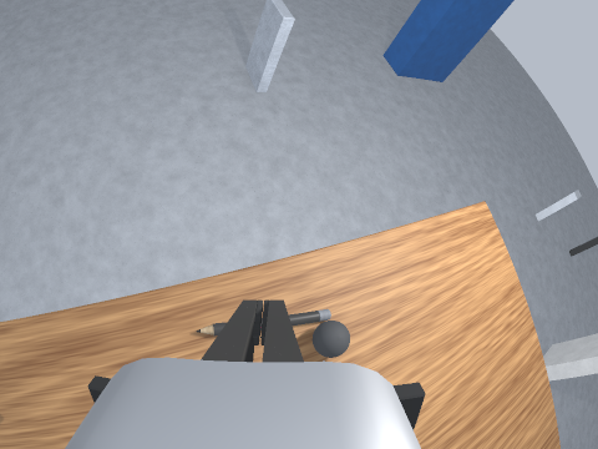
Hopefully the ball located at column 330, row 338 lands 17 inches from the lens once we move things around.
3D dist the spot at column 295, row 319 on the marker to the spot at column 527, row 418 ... 19 inches
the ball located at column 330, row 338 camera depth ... 12 inches
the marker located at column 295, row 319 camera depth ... 13 inches
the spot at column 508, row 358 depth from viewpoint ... 17 inches
